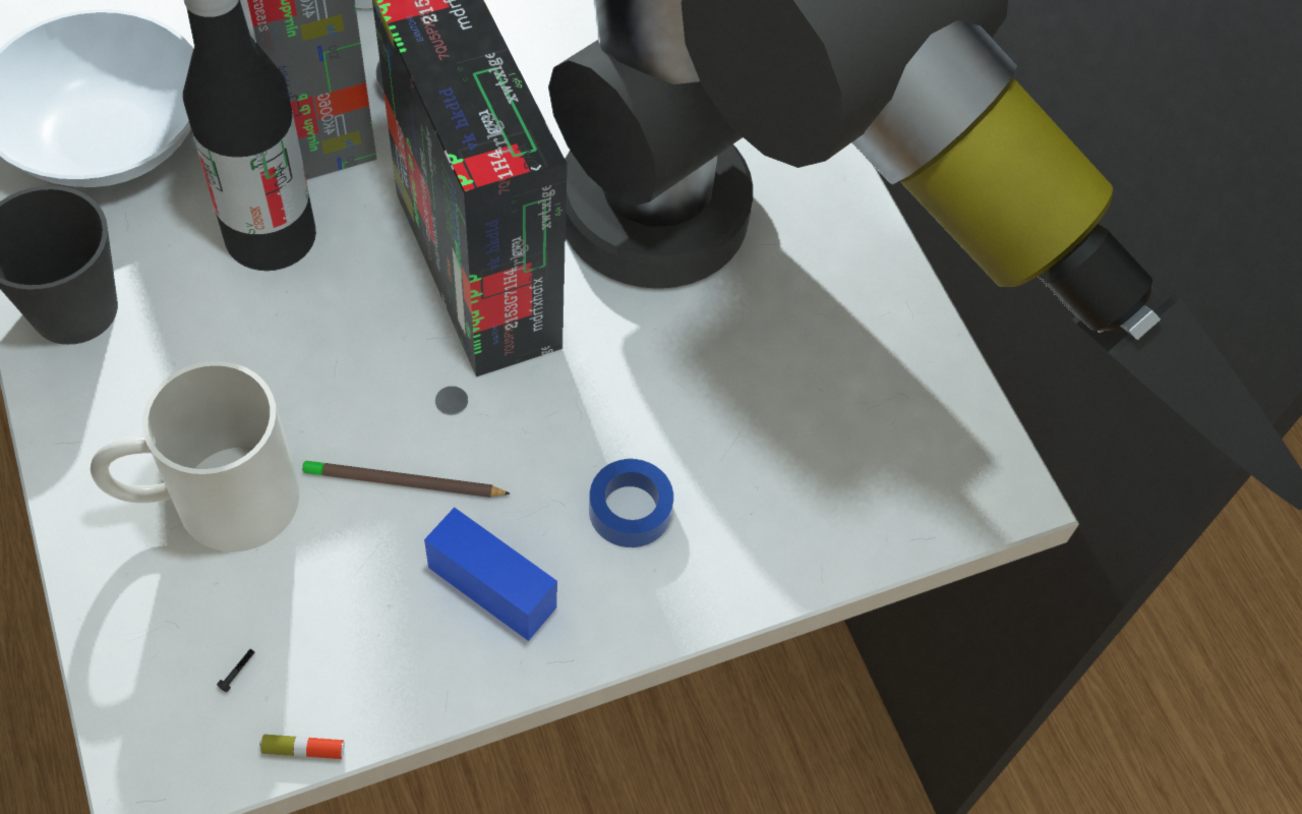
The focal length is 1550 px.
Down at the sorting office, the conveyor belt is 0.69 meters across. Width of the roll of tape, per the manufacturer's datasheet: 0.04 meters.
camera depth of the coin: 0.78 meters
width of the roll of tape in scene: 0.04 meters
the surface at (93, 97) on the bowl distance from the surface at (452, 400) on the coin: 0.28 meters
